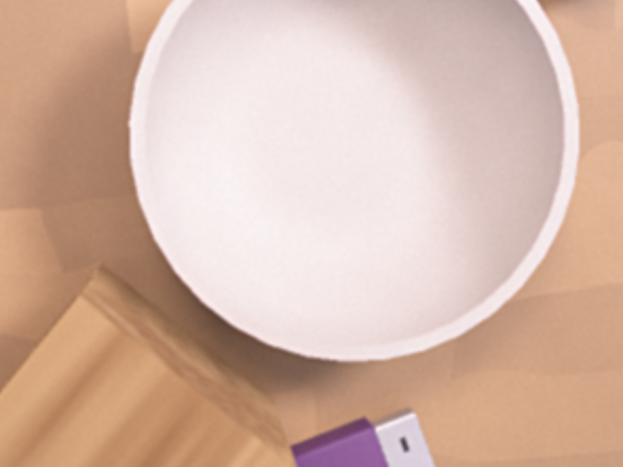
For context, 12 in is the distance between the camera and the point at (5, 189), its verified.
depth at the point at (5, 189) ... 12 in
